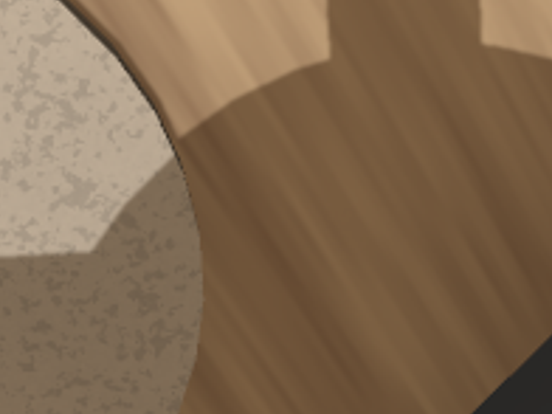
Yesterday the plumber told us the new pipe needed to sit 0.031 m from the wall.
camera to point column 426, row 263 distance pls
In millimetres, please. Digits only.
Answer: 149
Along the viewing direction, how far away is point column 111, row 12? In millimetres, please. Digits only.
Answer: 133
